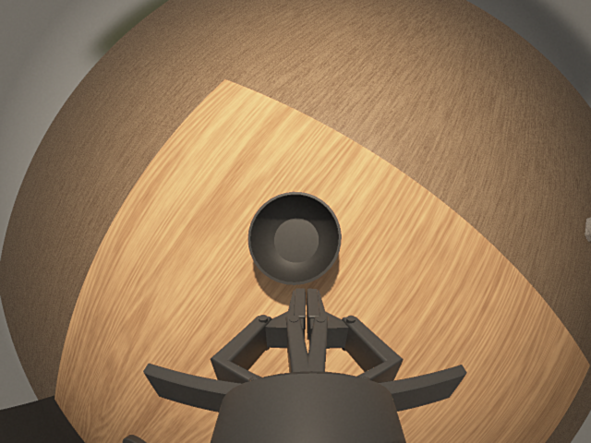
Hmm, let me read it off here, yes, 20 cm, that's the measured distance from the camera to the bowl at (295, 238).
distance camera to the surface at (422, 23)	106 cm
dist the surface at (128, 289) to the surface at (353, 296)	25 cm
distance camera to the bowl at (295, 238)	20 cm
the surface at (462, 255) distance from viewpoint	18 cm
